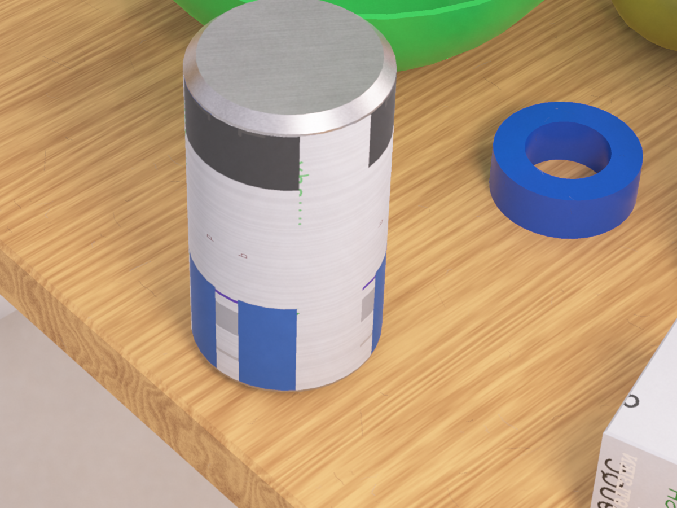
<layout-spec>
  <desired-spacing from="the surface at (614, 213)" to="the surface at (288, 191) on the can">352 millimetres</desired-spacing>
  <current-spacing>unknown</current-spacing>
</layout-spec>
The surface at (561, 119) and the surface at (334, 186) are 168 millimetres apart.
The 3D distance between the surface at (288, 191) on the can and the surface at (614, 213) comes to 170 millimetres.
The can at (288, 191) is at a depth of 647 millimetres.
